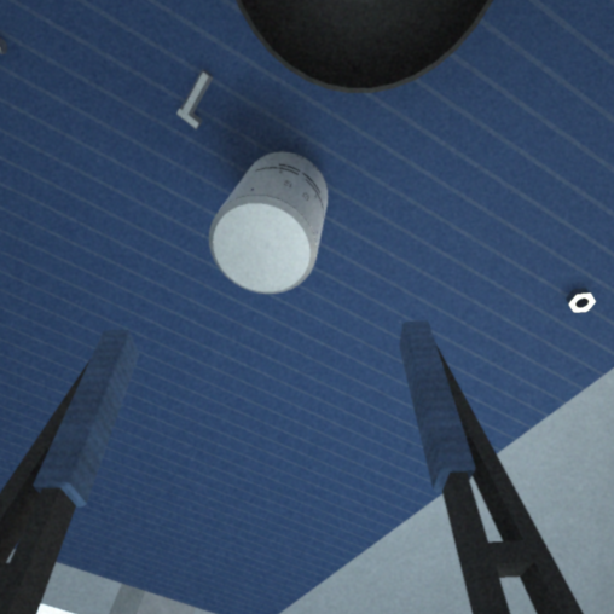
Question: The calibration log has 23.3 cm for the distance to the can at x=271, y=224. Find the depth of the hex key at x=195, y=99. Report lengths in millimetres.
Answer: 282

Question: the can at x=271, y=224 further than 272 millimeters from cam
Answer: No

